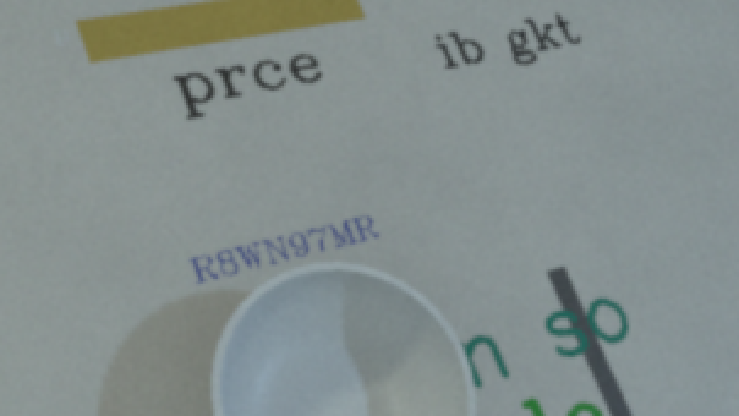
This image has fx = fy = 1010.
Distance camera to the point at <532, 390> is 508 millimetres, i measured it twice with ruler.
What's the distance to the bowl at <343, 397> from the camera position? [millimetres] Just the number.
470

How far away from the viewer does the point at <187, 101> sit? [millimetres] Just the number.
519

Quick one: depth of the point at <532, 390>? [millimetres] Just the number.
508

